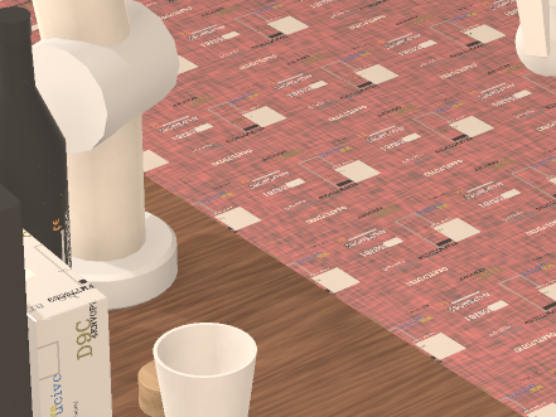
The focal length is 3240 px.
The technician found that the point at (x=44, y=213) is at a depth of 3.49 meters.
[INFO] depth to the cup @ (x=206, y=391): 3.34 meters
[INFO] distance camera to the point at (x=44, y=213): 3.49 meters
